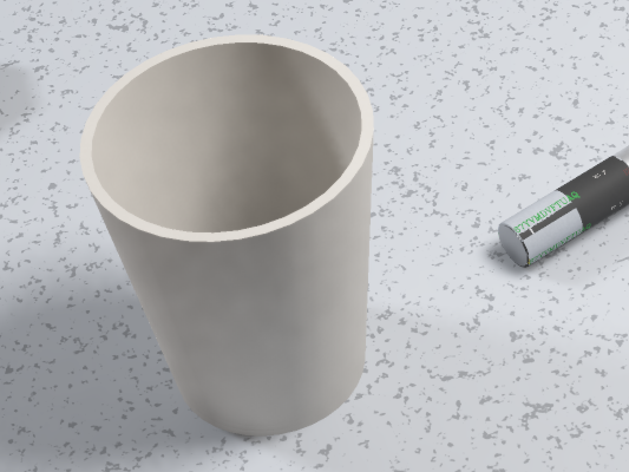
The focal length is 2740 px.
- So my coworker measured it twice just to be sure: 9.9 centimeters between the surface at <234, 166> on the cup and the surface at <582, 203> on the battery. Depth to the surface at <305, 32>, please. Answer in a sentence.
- It's 83.9 centimeters away.
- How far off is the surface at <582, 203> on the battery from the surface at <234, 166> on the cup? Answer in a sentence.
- I get 9.9 centimeters.
